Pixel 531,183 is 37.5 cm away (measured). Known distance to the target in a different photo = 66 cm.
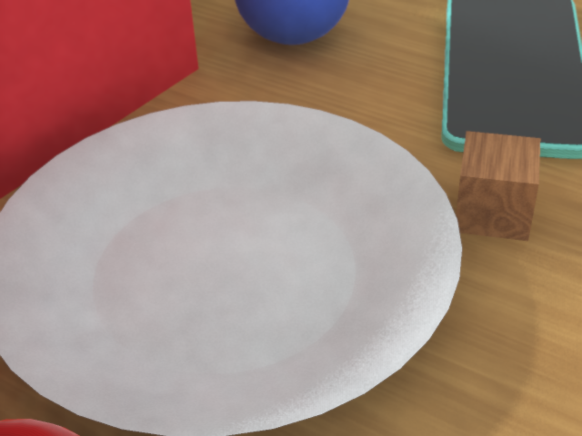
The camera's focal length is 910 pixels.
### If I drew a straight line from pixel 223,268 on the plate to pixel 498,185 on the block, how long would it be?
12 cm

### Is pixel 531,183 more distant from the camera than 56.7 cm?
Nope

